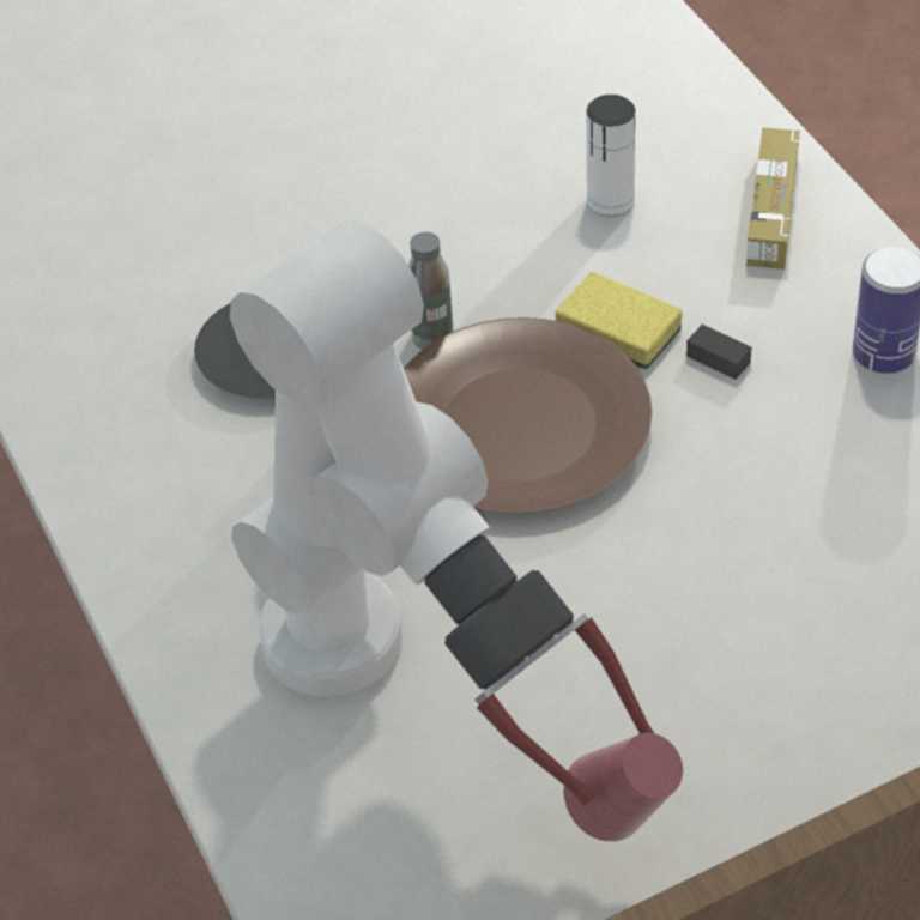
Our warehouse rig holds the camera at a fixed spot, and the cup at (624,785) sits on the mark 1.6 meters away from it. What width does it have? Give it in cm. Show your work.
Depth: about 160.0 cm (given)
Endpoints: (591, 751), (652, 812)
Size in the image = sqrt((652 - 591)^2 + (812 - 751)^2) = 86 px
Focal length: about 2150 px
True size = depth * size in the image / focal length = 160.0 * 86 / 2150 = 6.4 cm
